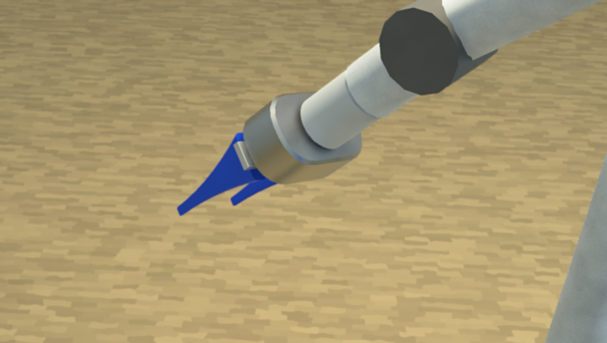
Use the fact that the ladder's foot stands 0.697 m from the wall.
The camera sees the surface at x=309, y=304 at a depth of 1.048 m.
